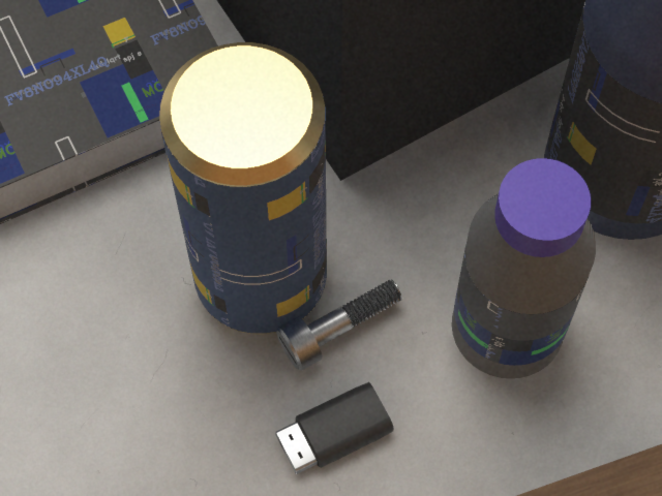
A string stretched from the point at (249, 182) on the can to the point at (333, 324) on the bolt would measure 0.12 m.
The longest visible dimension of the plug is 0.04 m.
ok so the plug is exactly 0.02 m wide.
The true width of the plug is 0.02 m.
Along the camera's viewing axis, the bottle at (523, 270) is 0.46 m out.
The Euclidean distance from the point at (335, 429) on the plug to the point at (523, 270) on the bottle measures 0.1 m.
